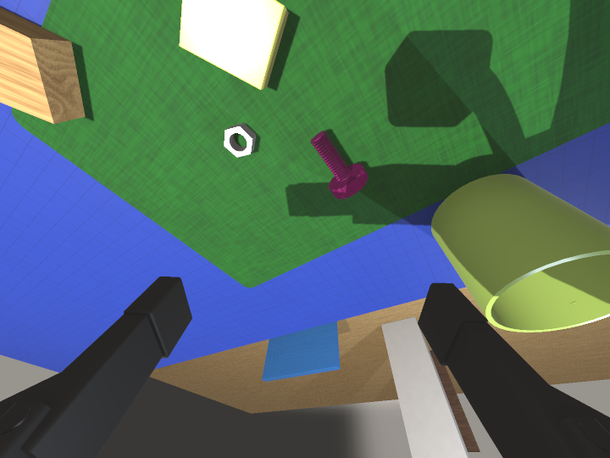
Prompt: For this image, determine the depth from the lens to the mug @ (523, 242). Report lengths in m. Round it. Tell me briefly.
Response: About 0.12 m from the camera.

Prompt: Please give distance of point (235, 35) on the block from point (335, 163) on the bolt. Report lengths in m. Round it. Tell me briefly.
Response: Roughly 0.09 m in a straight line.

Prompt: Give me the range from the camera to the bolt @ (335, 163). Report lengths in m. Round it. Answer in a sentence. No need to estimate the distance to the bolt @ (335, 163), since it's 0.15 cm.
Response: It looks closer to 0.15 m, so I'd double-check that 0.15 cm.

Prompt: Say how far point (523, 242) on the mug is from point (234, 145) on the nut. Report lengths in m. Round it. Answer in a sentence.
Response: It's about 0.19 m.

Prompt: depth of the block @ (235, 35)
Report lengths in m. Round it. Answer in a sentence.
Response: That's 0.11 m.

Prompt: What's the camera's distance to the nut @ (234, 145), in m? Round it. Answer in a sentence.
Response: It's roughly 0.16 m from the lens.

